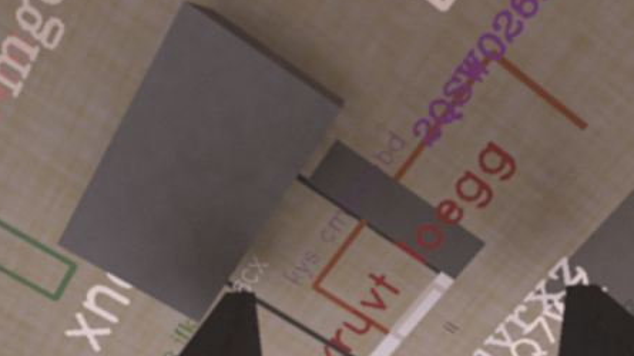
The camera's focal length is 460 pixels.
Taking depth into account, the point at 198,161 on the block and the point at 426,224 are 6.7 centimetres apart.
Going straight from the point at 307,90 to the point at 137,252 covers 6.1 centimetres.
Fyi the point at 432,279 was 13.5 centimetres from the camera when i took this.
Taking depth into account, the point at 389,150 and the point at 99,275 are 9.5 centimetres apart.
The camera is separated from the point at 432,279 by 13.5 centimetres.
